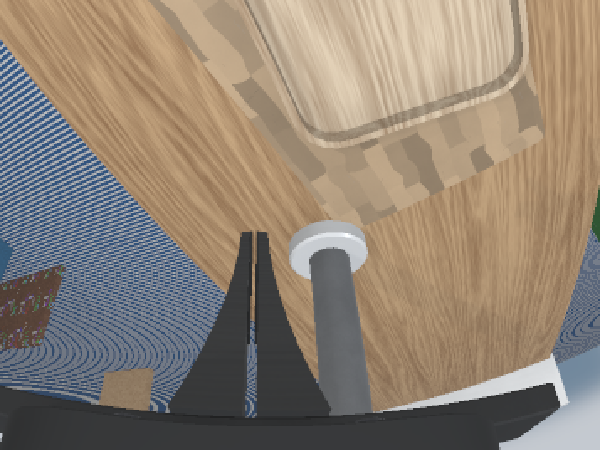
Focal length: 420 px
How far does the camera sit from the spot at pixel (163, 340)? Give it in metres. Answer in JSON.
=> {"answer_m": 2.494}
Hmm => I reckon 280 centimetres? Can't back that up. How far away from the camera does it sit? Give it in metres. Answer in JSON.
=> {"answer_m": 2.494}
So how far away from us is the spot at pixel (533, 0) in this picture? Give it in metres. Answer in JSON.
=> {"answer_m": 0.286}
